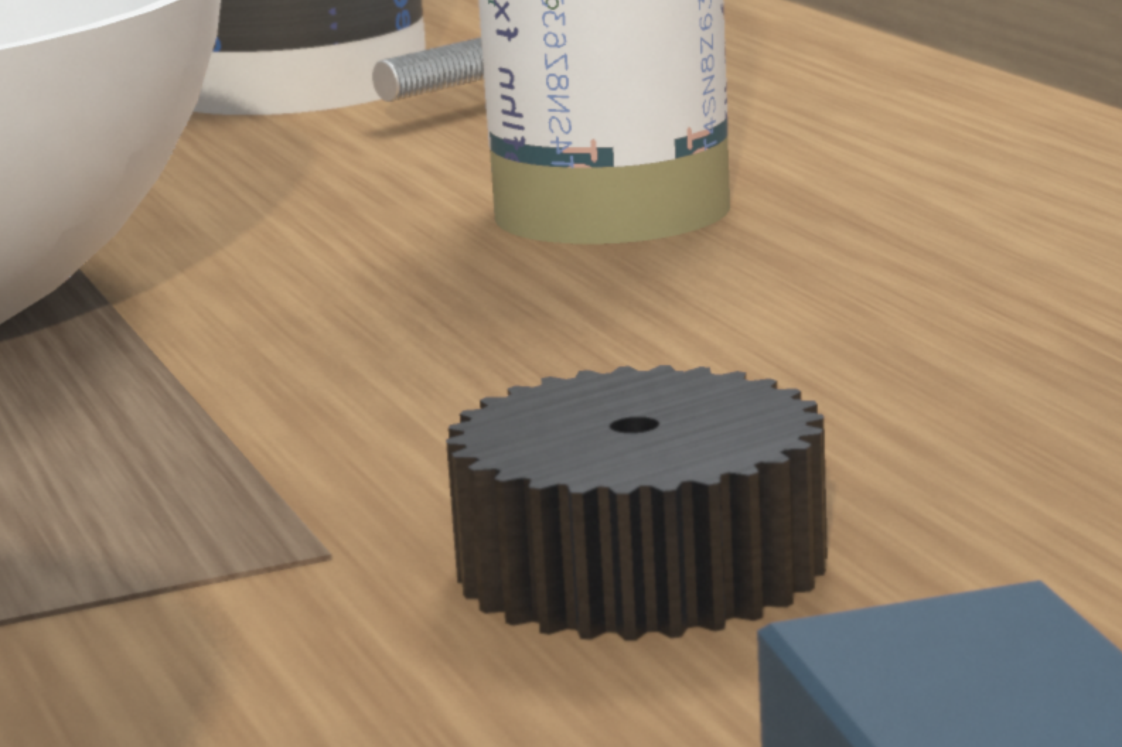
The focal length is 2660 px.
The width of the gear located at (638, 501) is 0.049 metres.
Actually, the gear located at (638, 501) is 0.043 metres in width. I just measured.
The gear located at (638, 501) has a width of 0.043 metres.
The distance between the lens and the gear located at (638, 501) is 0.291 metres.
